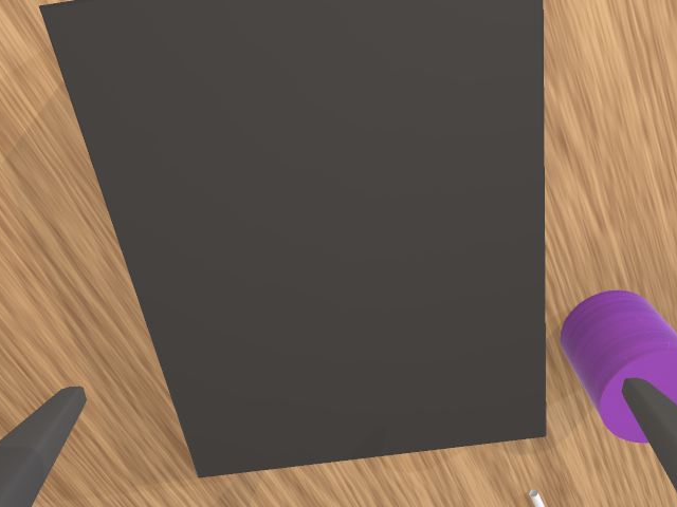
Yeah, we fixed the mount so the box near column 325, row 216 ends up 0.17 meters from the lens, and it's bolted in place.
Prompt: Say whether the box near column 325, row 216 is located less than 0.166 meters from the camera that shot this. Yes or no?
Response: no

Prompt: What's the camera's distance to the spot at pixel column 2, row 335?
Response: Depth: 0.266 meters.

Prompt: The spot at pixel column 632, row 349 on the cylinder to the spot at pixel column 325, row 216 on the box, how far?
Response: It comes to 0.13 meters.

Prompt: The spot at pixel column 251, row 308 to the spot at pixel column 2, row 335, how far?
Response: I get 0.146 meters.

